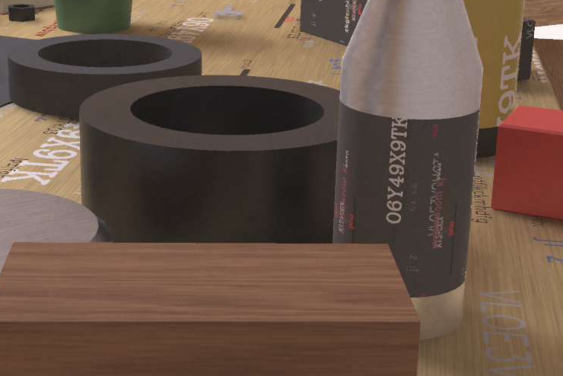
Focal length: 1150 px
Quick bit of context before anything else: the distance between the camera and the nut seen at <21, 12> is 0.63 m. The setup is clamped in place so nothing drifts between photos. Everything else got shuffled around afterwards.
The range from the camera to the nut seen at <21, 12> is 0.63 m.
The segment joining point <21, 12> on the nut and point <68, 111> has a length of 0.21 m.
